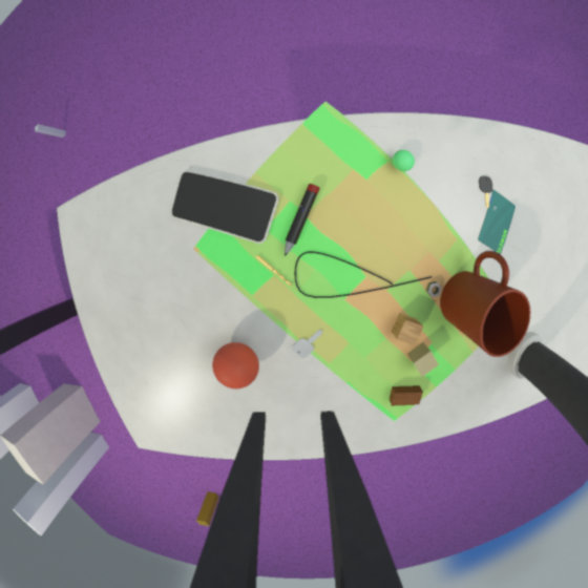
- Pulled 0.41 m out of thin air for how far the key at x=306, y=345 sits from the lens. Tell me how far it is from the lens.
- roughly 0.371 m
